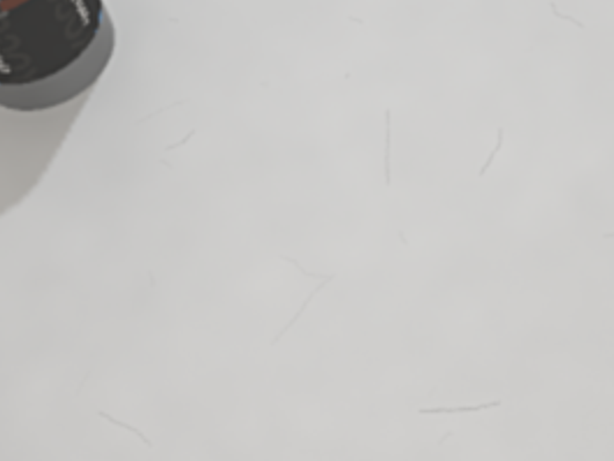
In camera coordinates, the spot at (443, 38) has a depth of 39.9cm.
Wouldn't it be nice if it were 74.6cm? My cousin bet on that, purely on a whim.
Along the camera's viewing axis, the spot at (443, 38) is 39.9cm out.
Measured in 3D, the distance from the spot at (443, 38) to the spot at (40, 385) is 17.8cm.
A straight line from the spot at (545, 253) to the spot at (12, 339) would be 17.1cm long.
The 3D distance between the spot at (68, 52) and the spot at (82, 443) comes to 13.7cm.
